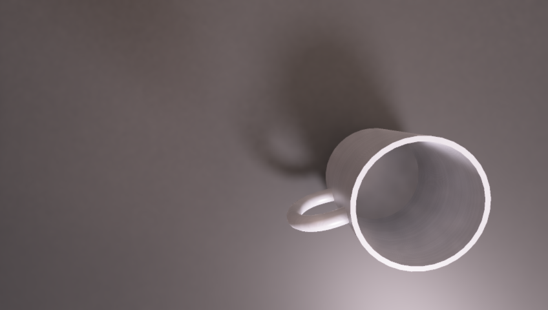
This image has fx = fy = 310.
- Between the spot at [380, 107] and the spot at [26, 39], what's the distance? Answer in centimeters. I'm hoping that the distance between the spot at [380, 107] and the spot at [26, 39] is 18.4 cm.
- 28.5 centimetres
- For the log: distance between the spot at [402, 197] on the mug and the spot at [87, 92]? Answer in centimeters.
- 26.8 centimetres
